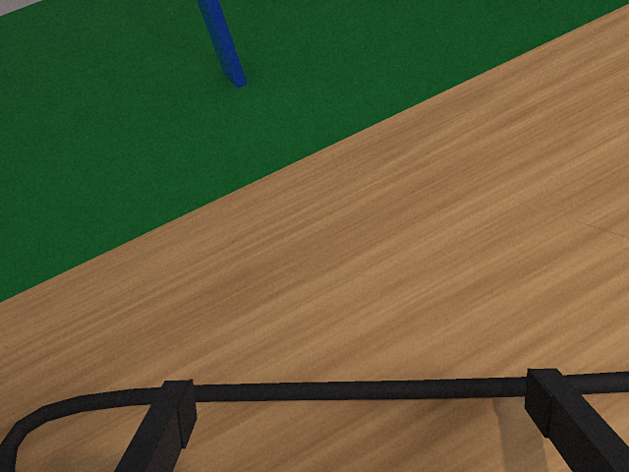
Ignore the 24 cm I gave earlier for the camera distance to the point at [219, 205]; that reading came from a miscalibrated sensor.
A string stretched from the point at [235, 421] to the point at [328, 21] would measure 234.8 cm.
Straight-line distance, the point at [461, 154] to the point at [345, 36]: 202.9 cm.
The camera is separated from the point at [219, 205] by 27.4 cm.
